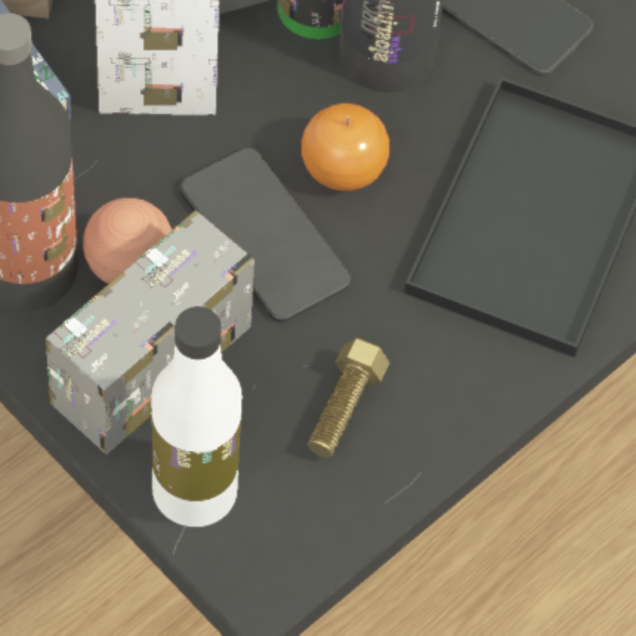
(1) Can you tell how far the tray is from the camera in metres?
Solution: 2.08
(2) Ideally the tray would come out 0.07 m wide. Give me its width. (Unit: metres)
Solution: 0.14
